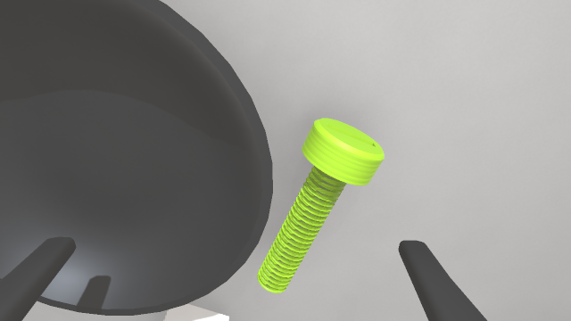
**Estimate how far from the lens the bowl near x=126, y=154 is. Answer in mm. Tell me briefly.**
111 mm from the camera.

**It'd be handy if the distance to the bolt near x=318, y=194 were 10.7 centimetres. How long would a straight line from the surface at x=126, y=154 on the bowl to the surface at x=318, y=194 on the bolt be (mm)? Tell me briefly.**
It comes to 63 mm.

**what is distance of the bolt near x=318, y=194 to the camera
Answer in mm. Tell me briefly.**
Its depth is about 104 mm.

